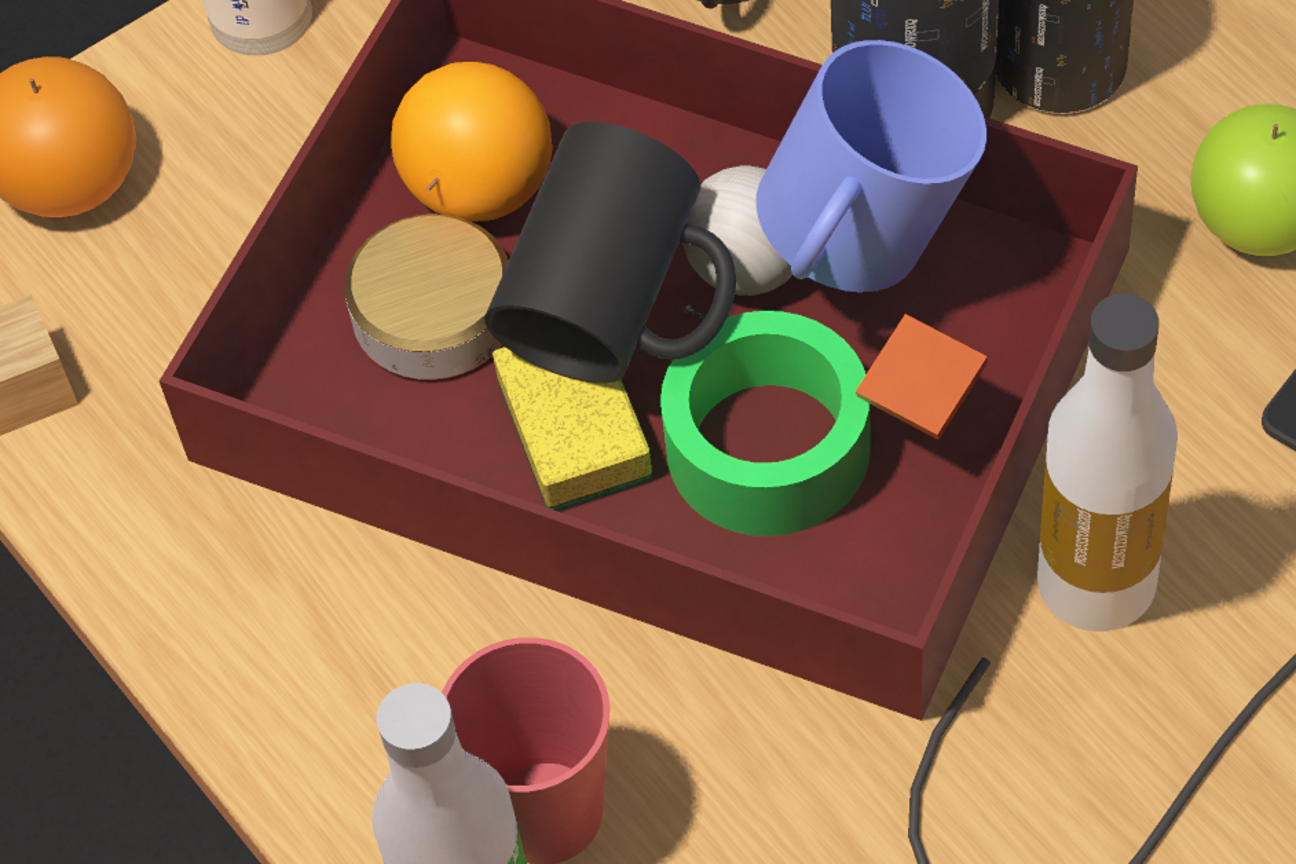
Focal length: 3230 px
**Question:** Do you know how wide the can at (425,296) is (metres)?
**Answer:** 0.07 meters.

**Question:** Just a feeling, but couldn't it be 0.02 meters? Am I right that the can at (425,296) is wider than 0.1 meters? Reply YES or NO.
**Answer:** NO.

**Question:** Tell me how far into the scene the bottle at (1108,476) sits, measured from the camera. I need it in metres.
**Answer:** 1.47 meters.

